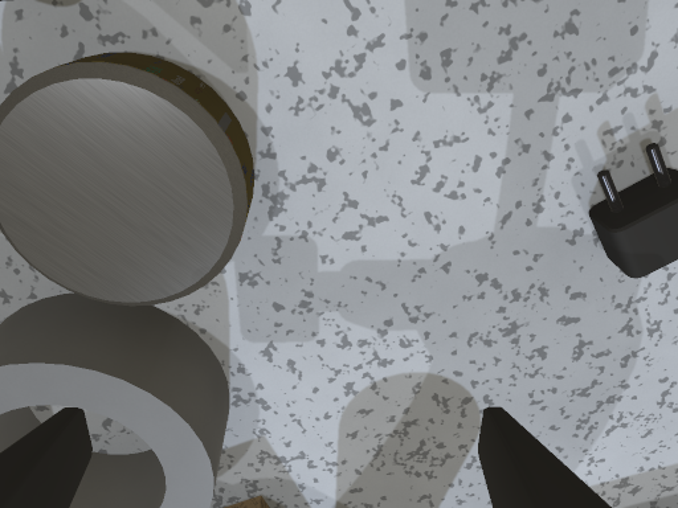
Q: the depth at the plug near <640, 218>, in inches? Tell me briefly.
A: 7.9 in from the camera.
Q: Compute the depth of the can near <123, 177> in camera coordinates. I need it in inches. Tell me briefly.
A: Close to 6.8 in.
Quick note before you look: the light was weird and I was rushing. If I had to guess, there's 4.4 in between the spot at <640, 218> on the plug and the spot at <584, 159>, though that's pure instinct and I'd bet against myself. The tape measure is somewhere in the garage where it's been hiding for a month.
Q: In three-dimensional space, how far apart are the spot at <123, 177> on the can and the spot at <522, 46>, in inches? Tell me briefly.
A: About 5.7 in apart.
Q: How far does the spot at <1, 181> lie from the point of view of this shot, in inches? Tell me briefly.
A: Estimated at 6.7 in.
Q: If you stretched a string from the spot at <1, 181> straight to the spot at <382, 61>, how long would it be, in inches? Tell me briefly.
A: Straight line: 5.2 in.
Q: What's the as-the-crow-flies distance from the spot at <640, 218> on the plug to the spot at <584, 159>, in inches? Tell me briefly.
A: Around 1.2 in, point to point.
